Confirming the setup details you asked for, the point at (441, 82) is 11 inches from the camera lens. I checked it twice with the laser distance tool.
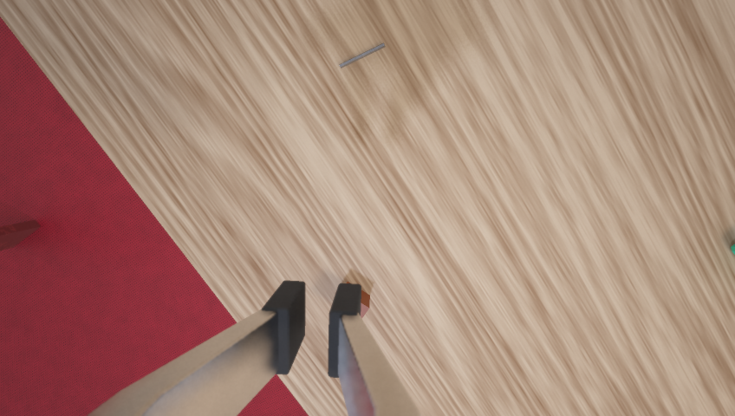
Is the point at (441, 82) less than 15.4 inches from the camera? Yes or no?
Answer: Yes
